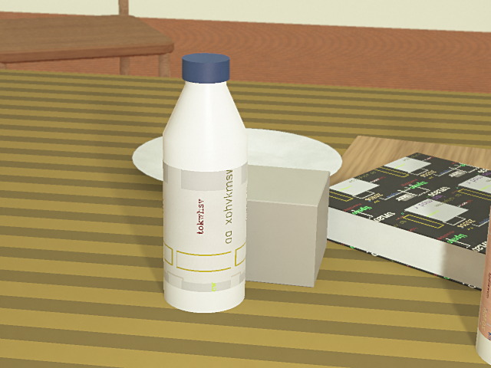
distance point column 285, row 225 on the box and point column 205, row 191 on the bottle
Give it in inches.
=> 3.2 inches or so.
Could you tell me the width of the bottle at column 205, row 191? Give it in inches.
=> 2.1 inches, roughly.
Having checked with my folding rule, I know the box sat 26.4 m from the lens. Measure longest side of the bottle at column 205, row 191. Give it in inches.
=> I'd say 6.6 inches.
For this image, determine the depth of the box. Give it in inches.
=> I think there's been a mix-up: it looks like 26.4 inches, not 26.4 m.
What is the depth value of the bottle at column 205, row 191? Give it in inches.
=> That's 24.2 inches.
